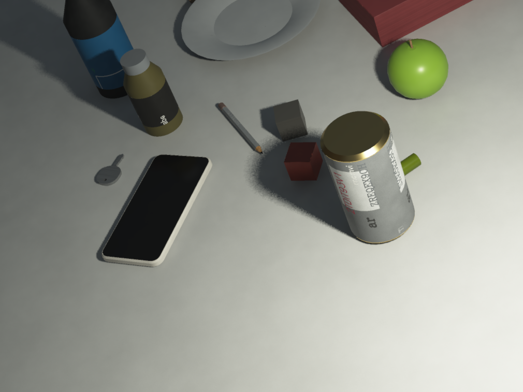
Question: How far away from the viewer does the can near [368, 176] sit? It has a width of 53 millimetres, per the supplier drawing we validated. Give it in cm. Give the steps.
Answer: Physical size = 5.3 cm (from the question)
Edge pixels: (336, 188), (401, 165)
Size in pixels = √((401 − 336)² + (188 − 165)²) = 69 px
Focal length ≈ 1200 px
Depth = focal length × physical size / size in pixels = 1200 × 5.3 / 69 = 92.2 cm
